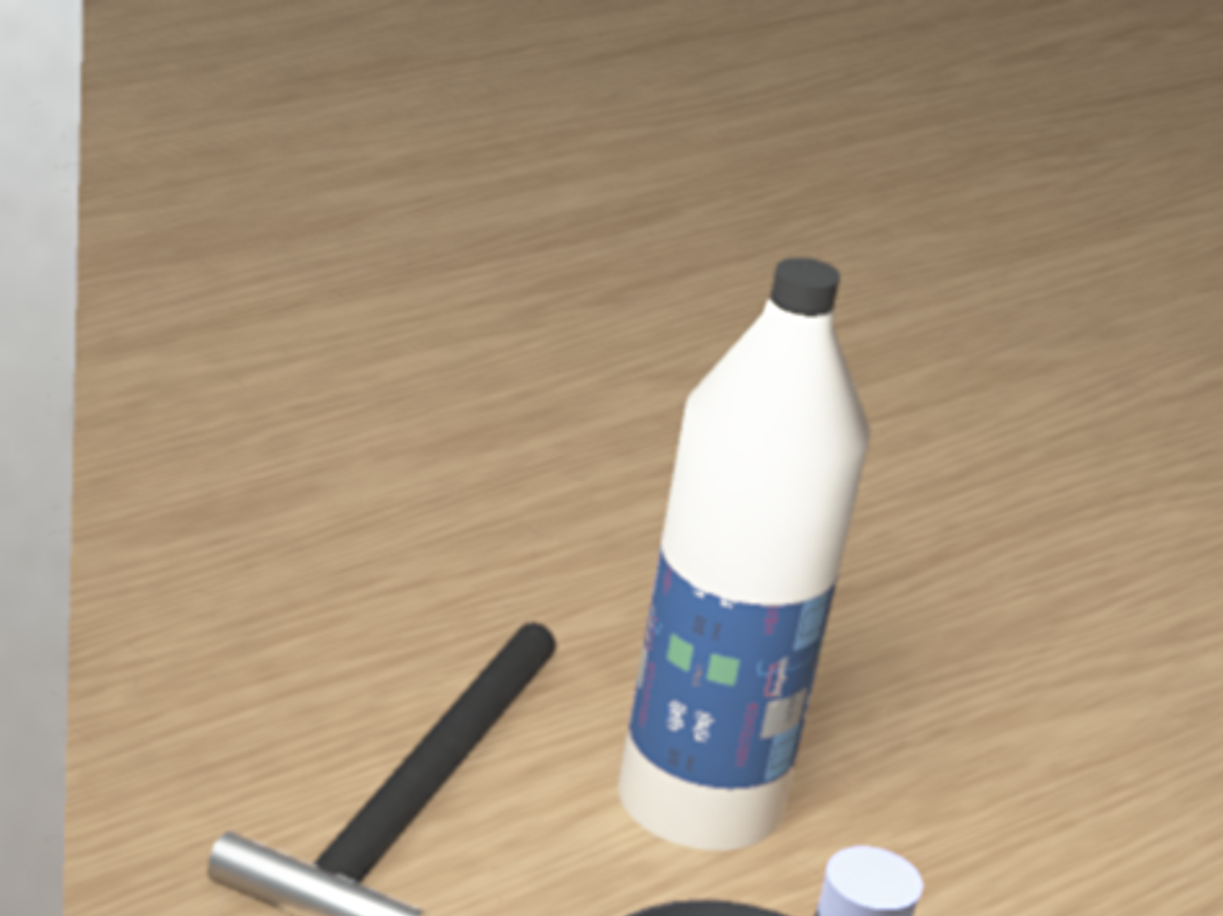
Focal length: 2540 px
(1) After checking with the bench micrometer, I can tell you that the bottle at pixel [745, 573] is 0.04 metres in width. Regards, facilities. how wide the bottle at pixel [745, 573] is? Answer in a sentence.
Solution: The width of the bottle at pixel [745, 573] is 0.04 metres.
